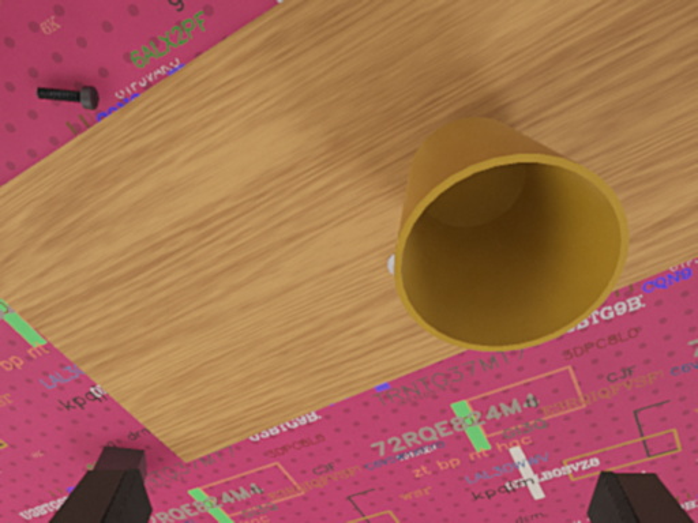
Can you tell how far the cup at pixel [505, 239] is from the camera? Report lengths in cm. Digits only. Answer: 28.1
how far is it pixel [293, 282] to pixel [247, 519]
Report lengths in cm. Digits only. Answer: 25.1
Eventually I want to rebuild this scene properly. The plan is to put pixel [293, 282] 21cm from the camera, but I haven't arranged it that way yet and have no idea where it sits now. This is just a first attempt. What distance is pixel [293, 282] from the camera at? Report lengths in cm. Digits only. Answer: 32.4
